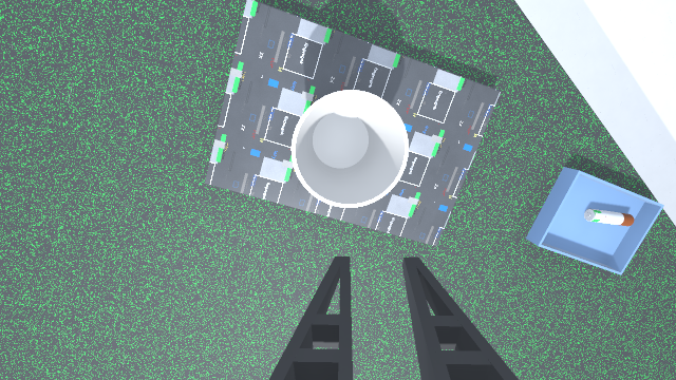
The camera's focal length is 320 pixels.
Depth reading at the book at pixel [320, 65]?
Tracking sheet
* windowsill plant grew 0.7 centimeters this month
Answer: ~29.2 centimeters
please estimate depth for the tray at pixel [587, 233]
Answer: ~37.9 centimeters
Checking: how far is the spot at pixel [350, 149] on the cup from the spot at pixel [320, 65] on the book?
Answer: ~8 centimeters
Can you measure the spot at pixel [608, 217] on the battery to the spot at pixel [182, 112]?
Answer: ~46.7 centimeters
